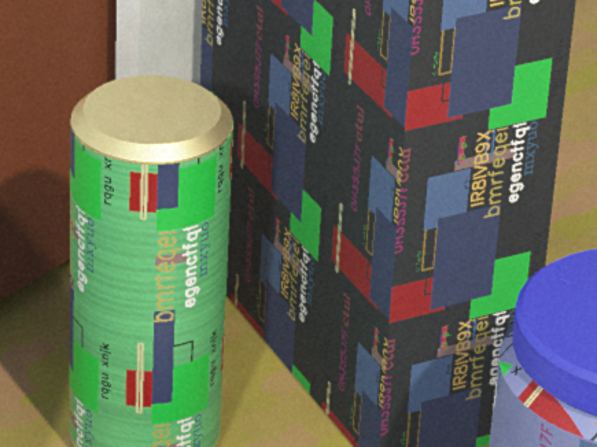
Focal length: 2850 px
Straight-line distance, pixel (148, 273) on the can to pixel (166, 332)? Approximately 2.5 cm.
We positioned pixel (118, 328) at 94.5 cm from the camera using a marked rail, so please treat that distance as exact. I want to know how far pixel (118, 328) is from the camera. 94.5 cm.
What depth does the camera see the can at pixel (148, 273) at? Approximately 93.2 cm.
